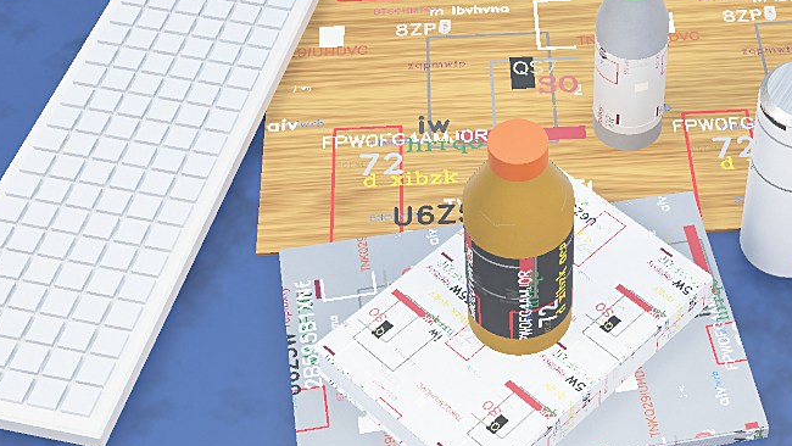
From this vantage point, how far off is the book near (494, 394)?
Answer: 88.7 cm
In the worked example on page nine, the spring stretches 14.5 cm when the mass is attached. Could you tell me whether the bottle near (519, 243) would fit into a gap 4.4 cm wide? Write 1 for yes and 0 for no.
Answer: 0
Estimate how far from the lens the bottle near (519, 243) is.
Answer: 83.8 cm
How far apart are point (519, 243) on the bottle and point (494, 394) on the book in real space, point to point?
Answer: 9.9 cm
